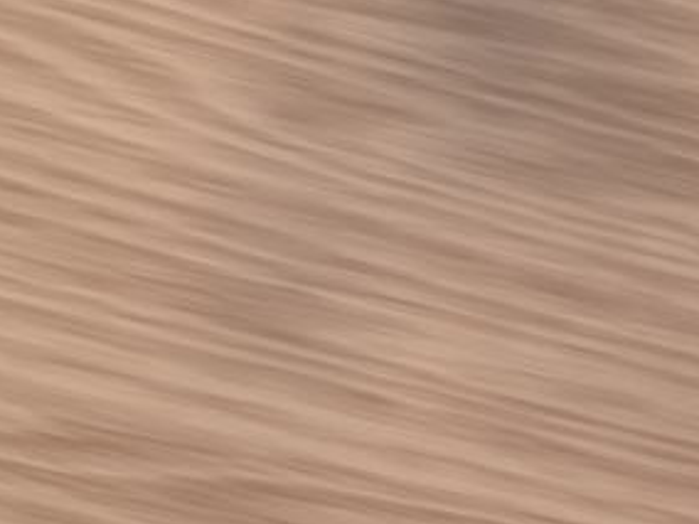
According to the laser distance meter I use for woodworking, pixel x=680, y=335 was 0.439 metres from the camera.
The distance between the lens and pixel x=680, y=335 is 0.439 metres.
